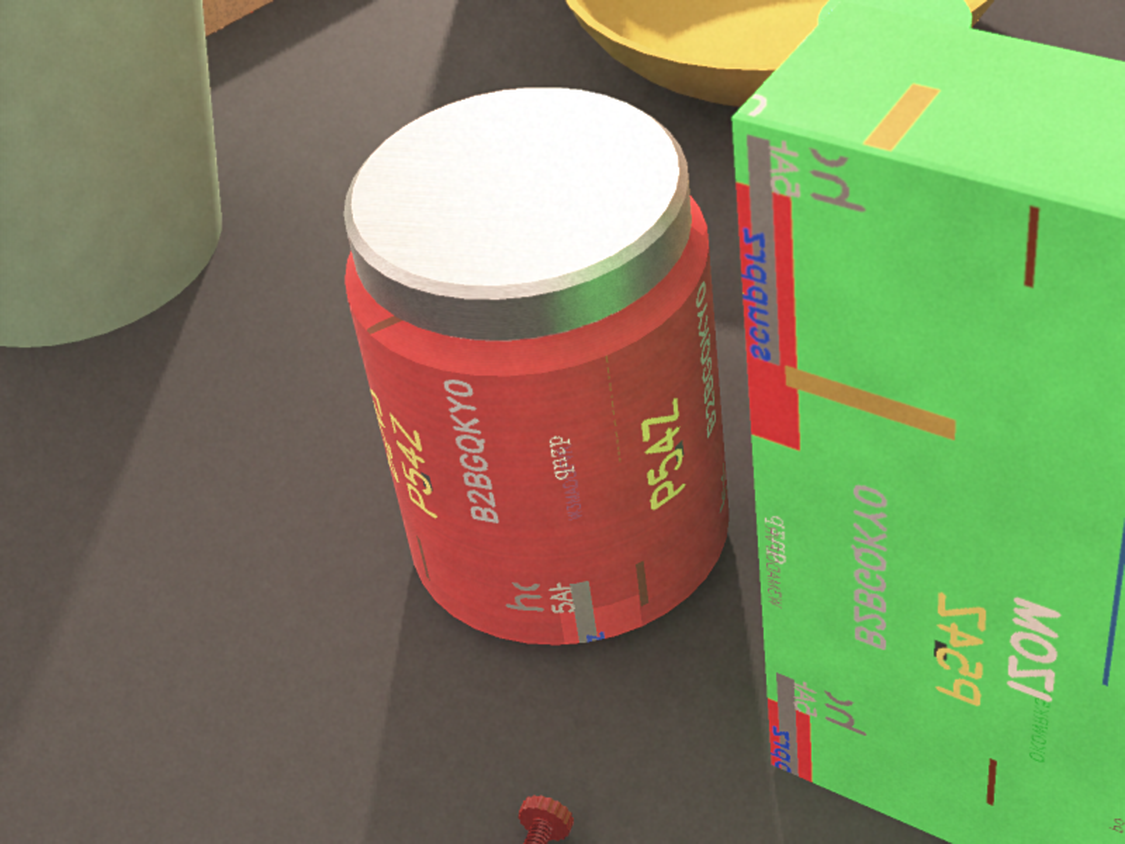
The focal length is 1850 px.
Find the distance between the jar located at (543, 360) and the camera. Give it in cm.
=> 38.4
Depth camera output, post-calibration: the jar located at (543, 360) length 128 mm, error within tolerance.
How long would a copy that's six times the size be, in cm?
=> 76.8
